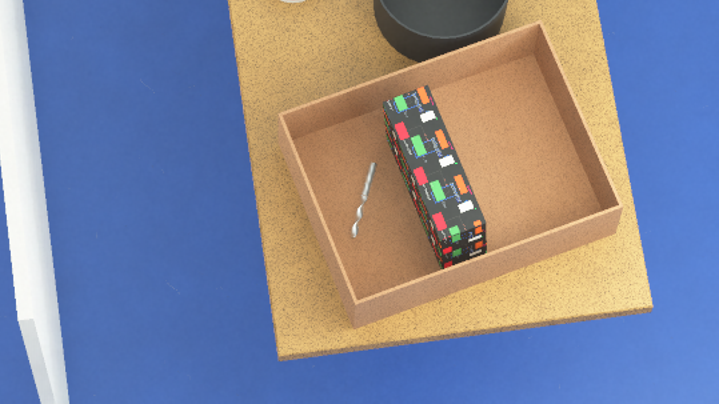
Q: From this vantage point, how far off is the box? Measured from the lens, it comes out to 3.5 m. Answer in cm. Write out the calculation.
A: Depth = 350.0 cm (given)
No estimate is needed, so the answer is 350.0 cm.
